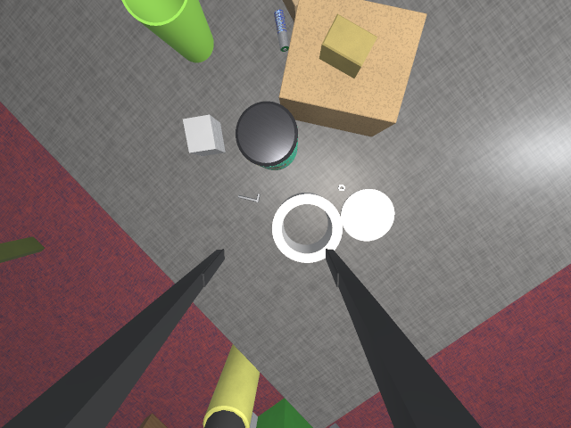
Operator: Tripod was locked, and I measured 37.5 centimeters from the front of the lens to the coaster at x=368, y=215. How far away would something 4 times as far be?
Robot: 150 centimeters
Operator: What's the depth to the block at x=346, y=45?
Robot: ~23.4 centimeters
